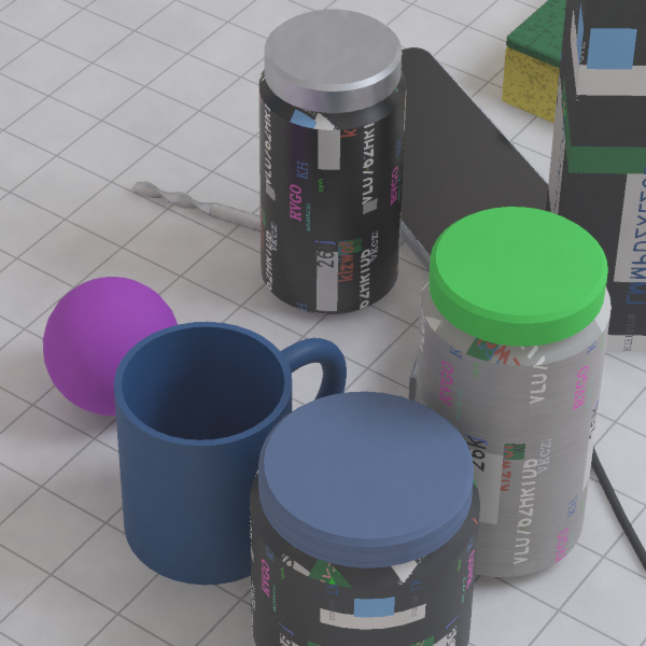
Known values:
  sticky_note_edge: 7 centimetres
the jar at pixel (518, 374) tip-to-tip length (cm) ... 15
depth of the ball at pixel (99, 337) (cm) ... 94
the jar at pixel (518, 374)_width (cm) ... 7
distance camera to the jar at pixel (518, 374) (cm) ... 82
